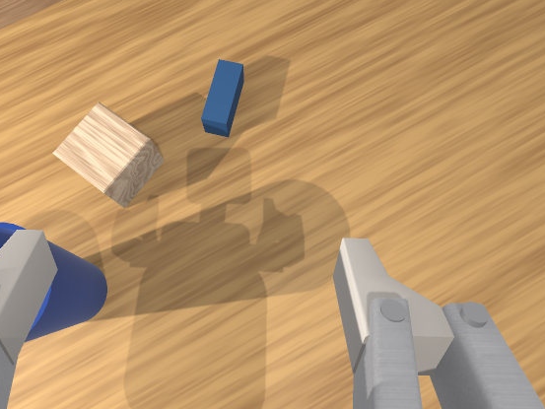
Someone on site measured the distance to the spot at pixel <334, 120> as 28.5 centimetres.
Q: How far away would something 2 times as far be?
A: That comes to 57 centimetres.
